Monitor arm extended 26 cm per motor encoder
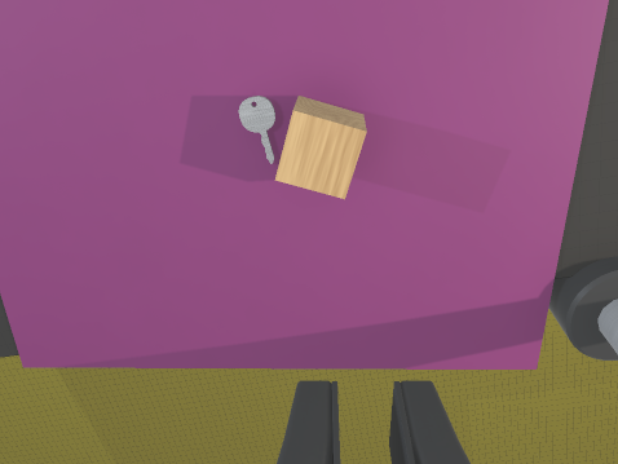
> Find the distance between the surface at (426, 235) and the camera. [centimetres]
40.8
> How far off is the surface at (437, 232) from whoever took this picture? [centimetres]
40.6
